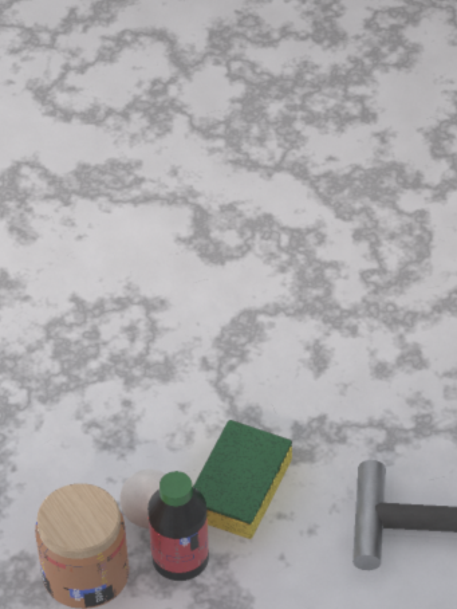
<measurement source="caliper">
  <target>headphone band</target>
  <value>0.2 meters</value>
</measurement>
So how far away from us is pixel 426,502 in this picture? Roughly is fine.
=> 2.2 meters
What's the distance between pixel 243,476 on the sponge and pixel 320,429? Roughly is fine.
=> 0.1 meters
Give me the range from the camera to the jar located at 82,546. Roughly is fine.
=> 2 meters
